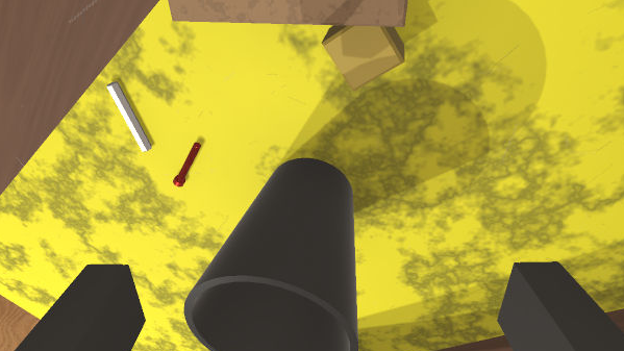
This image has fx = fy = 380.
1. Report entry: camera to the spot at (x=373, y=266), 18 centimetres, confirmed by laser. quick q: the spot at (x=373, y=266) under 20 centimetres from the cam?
Yes
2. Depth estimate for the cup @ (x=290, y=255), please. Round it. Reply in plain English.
It's 10 centimetres away.
